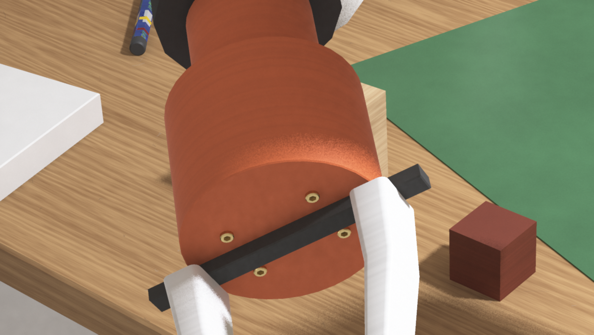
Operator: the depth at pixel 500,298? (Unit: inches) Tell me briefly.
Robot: 38.7 inches.
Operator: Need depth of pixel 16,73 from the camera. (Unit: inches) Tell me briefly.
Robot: Roughly 46.1 inches from the viewpoint.
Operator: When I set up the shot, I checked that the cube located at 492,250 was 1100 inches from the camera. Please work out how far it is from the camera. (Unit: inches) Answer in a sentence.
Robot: 1100 inches can't be right. It looks like about 38.2 inches.
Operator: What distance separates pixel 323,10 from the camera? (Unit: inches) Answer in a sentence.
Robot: The depth is 28.7 inches.
